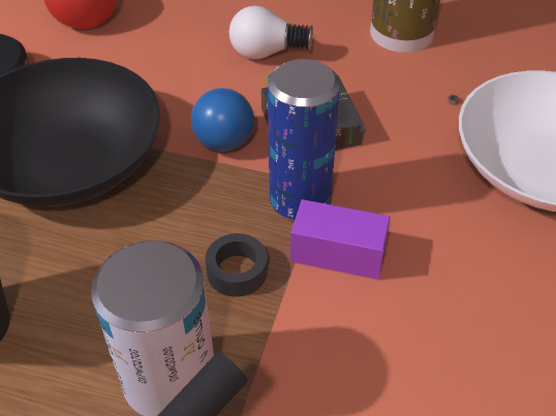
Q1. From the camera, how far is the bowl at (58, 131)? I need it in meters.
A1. Somewhere near 0.697 m.

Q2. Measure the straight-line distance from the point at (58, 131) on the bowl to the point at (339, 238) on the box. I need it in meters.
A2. Estimated: 0.297 m.

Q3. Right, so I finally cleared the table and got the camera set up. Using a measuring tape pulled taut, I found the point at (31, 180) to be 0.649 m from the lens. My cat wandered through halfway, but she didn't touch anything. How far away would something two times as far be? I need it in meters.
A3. That comes to 1.298 m.

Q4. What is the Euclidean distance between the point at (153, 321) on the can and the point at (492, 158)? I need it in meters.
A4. I get 0.375 m.

